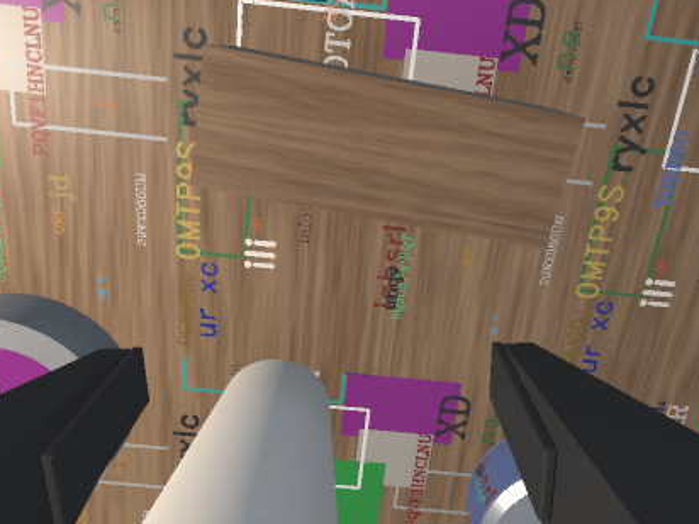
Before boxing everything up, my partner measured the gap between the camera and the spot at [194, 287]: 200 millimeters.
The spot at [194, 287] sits 200 millimeters from the camera.
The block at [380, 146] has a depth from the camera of 142 millimeters.
